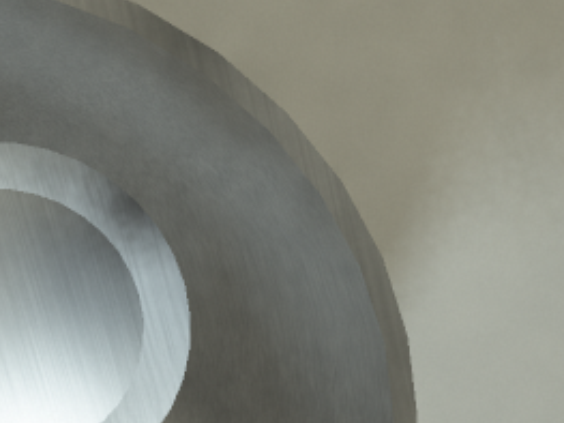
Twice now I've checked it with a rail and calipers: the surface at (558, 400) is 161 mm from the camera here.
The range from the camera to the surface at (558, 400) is 161 mm.
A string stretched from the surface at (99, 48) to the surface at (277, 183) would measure 30 mm.
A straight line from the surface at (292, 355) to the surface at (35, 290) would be 46 mm long.
